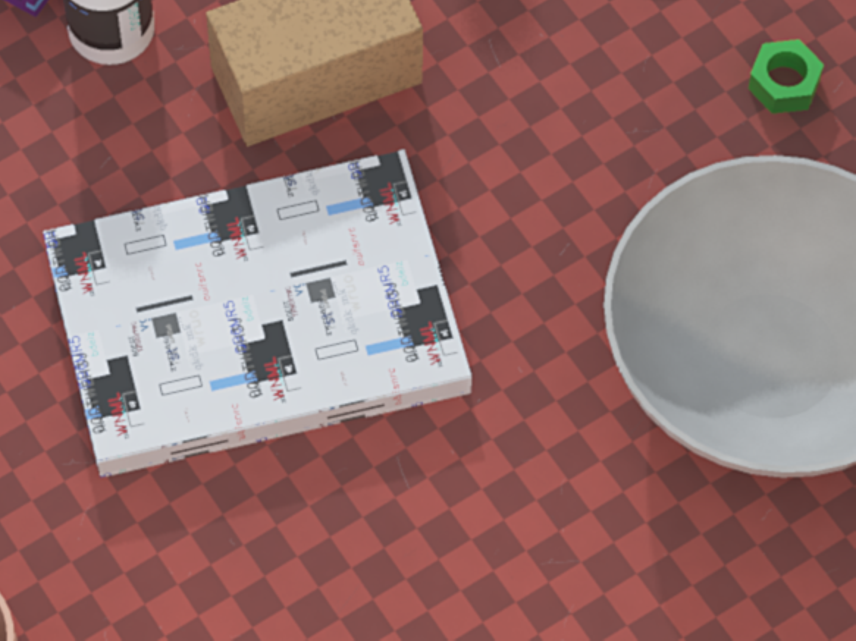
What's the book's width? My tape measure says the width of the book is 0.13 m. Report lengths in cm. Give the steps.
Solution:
Physical span ≈ 13.0 cm (your figure)
Answer: 13.0 cm
